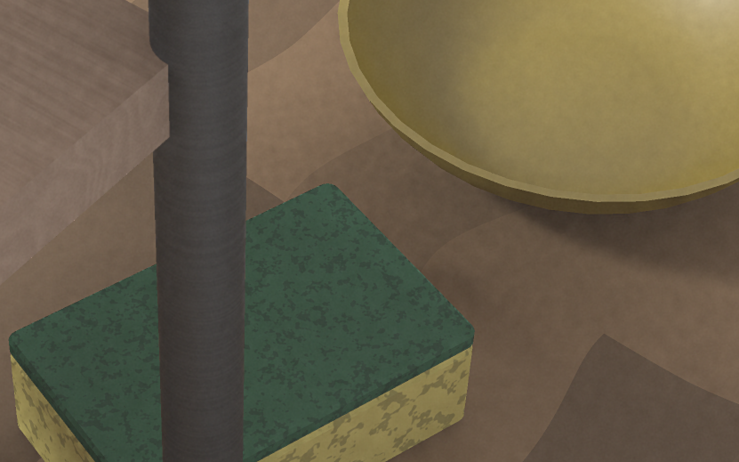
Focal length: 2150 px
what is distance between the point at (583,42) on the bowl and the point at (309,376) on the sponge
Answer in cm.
20.1
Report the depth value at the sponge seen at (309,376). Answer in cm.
56.9
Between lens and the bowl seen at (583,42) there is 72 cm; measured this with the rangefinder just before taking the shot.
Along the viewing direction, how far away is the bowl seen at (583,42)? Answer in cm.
72
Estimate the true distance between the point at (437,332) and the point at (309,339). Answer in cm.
3.5
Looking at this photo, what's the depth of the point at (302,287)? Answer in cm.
59.1
